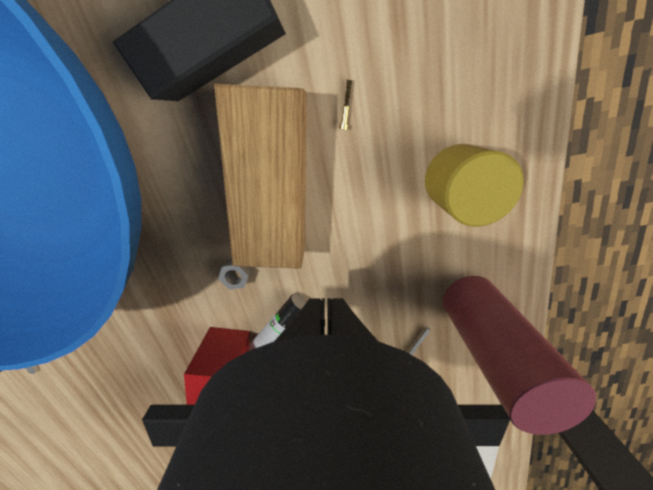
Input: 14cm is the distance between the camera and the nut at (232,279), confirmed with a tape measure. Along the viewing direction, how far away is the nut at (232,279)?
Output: According to the information above, 14cm.
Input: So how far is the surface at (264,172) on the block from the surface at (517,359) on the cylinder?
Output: 10.5cm
